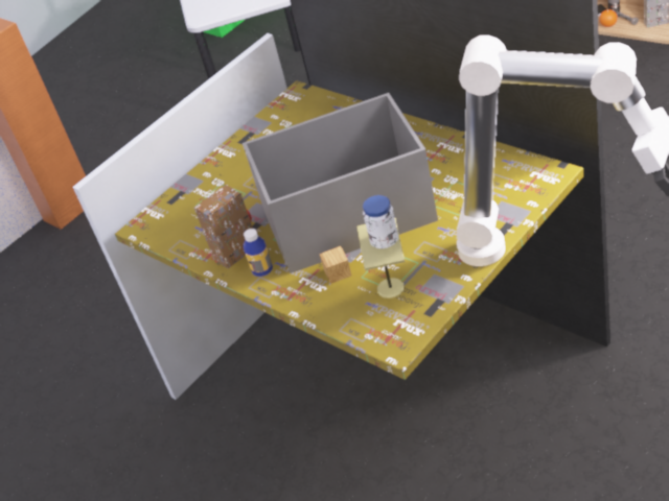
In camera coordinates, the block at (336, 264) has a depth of 247 cm.
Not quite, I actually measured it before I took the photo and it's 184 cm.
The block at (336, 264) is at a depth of 184 cm.
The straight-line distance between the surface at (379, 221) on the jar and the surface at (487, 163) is 19 cm.
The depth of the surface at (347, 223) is 187 cm.
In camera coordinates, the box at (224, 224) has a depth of 189 cm.
